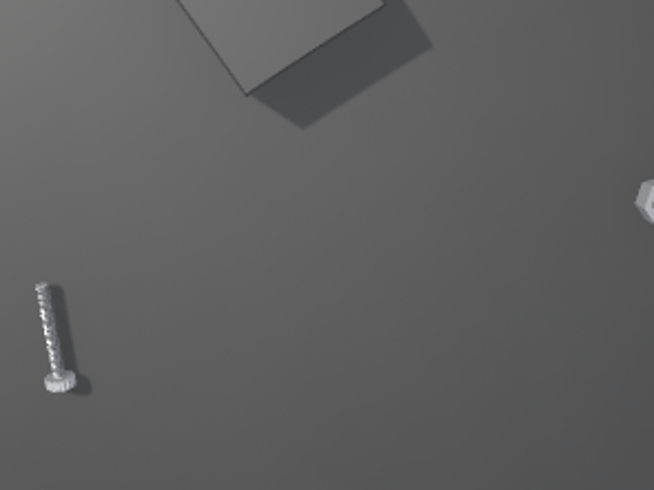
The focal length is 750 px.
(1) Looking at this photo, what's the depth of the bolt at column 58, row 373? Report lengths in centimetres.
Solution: 21 centimeters
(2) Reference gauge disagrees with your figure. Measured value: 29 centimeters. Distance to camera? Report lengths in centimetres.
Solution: 29 centimeters
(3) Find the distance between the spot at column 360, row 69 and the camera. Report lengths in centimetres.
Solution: 28 centimeters
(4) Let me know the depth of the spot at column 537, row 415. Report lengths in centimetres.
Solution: 33 centimeters
